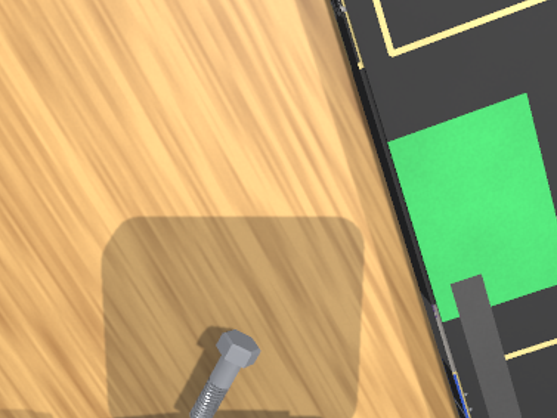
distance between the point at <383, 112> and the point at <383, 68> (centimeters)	0.9
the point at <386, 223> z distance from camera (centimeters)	12.5
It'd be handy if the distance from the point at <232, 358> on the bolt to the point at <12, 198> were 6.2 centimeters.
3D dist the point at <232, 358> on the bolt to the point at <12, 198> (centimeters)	6.6
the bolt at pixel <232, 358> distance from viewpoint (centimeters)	12.1
